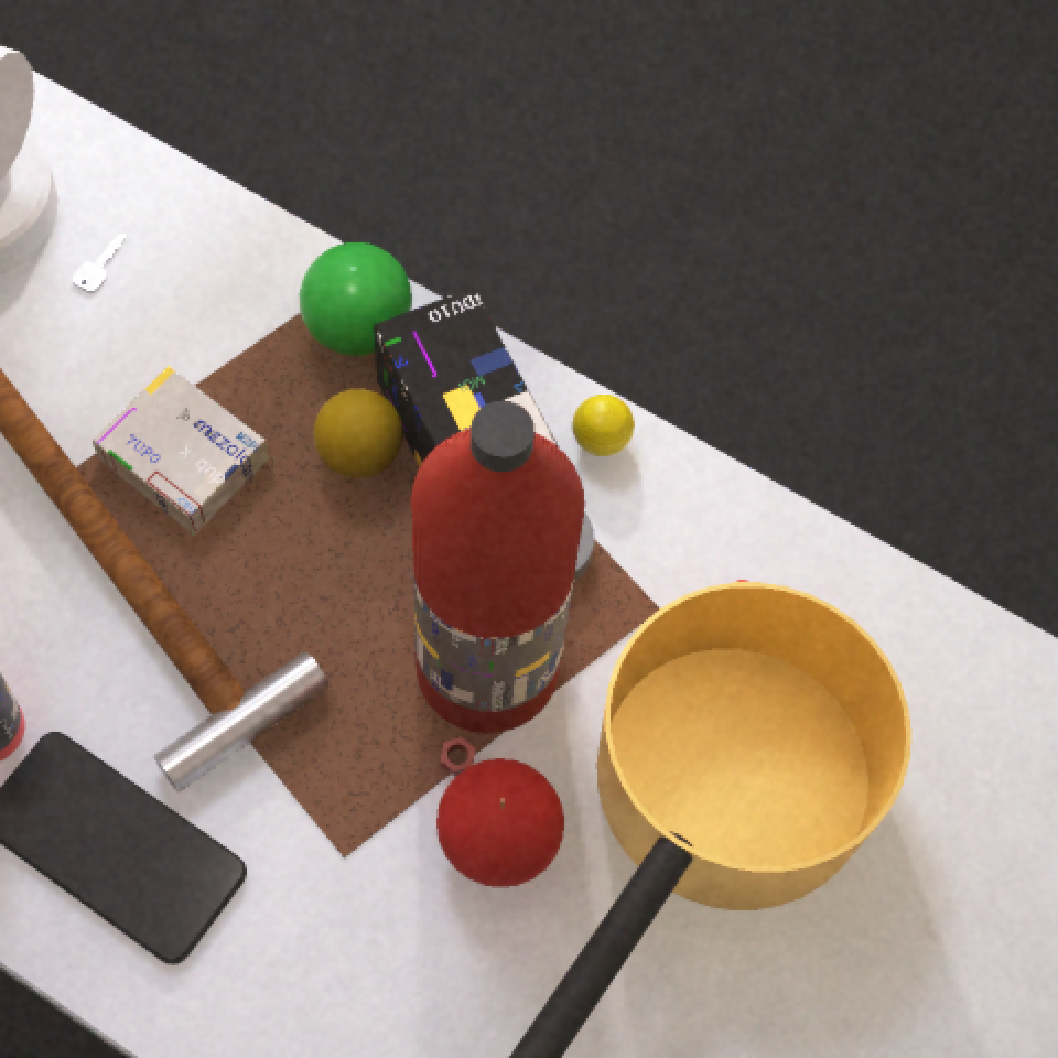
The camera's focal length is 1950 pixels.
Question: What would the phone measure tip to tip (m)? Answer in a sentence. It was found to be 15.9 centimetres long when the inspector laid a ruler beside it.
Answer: The true length of the phone, not its pixel size, is 0.159 m.

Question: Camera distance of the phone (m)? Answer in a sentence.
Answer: The depth of the phone is 1.197 m.

